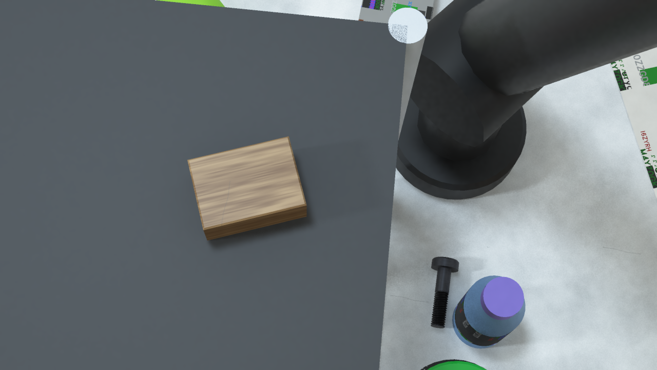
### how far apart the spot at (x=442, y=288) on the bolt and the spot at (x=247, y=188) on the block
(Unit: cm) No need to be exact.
36 centimeters

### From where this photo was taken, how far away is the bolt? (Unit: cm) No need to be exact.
83 centimeters

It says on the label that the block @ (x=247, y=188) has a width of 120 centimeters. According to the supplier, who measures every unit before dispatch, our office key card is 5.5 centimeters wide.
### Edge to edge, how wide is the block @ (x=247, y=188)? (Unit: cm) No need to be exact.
About 5 centimeters, going by the photo. Is 120 centimeters a typo?

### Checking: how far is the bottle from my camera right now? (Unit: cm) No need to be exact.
74 centimeters

